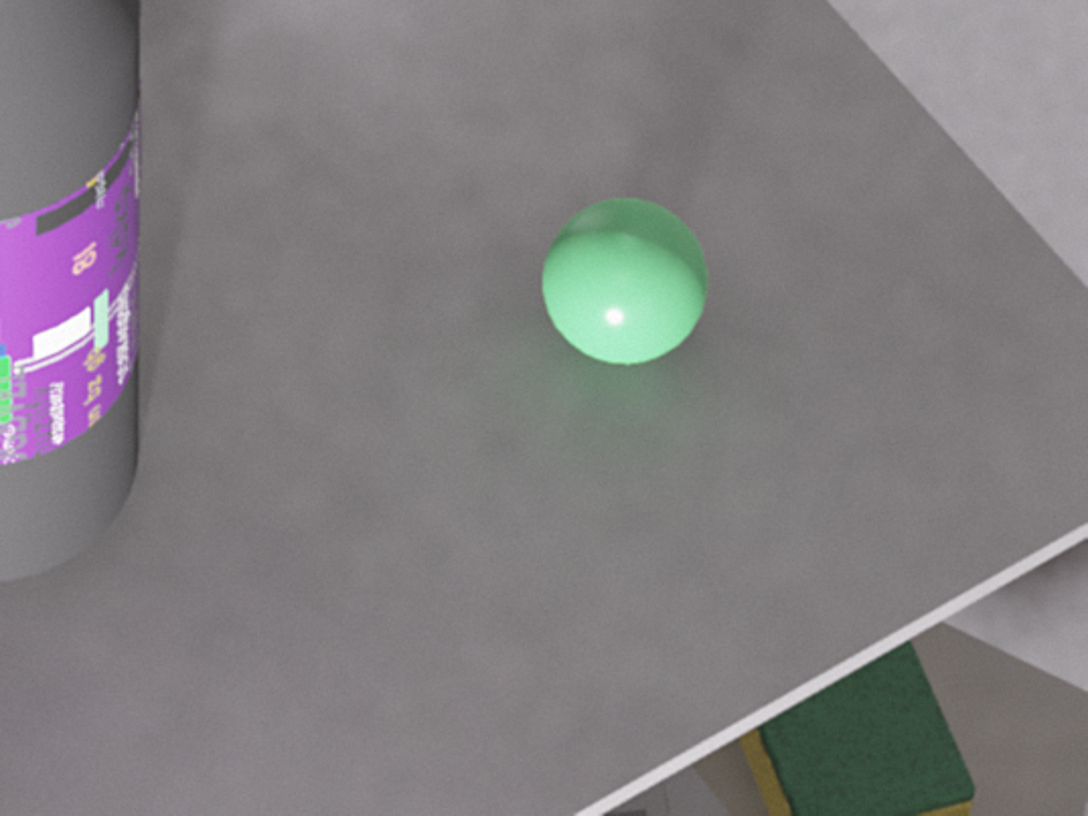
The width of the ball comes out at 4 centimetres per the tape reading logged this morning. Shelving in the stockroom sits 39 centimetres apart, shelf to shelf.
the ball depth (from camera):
136 centimetres
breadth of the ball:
4 centimetres
